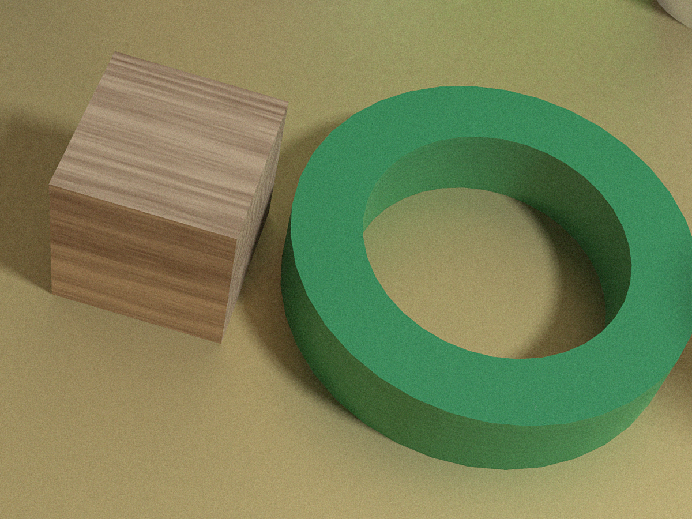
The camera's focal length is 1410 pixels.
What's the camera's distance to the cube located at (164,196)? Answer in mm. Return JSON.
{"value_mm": 351}
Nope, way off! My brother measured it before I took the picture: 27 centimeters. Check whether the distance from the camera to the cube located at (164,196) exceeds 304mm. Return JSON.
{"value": false}
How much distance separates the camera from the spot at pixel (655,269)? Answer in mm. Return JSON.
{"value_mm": 302}
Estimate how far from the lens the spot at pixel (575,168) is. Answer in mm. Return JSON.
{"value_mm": 316}
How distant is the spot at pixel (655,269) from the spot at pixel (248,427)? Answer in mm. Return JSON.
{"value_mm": 93}
